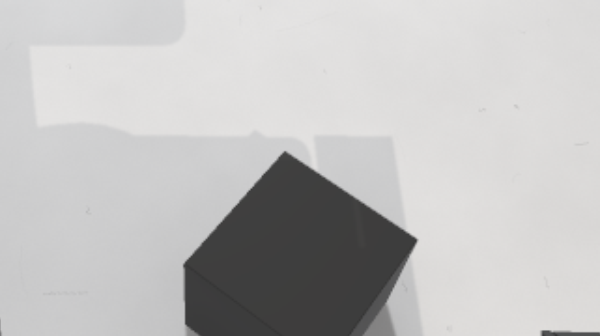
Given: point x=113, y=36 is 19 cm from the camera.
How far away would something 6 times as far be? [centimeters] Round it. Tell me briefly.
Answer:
That comes to 114 cm.
